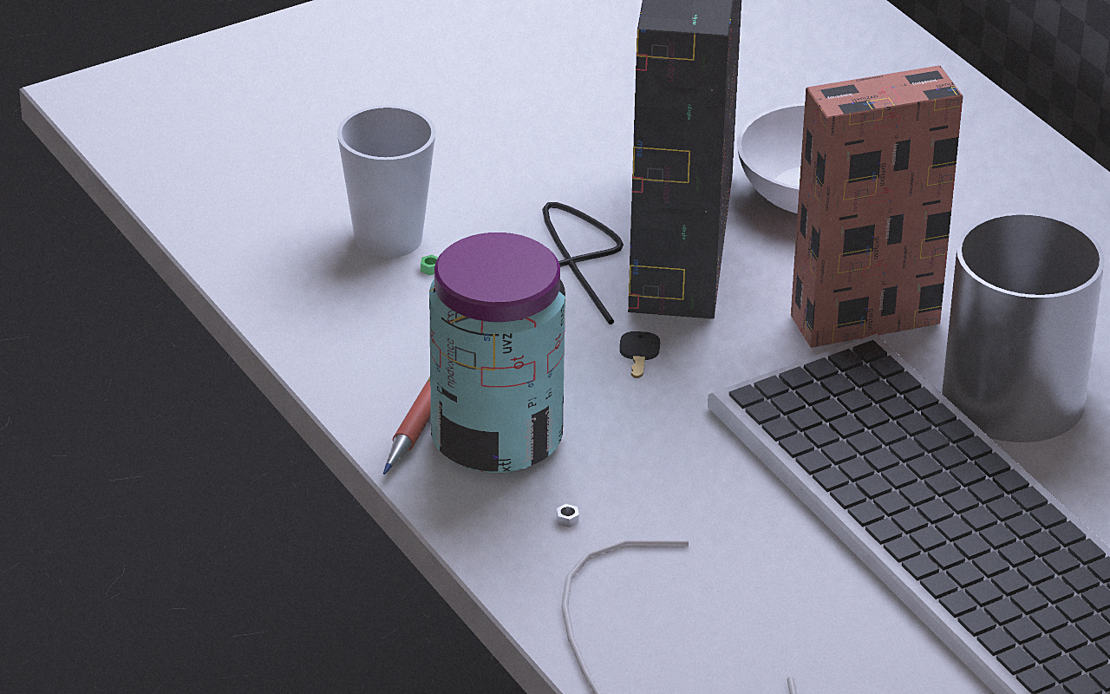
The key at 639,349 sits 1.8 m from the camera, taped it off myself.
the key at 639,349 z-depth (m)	1.8
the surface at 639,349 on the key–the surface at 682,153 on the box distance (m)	0.1
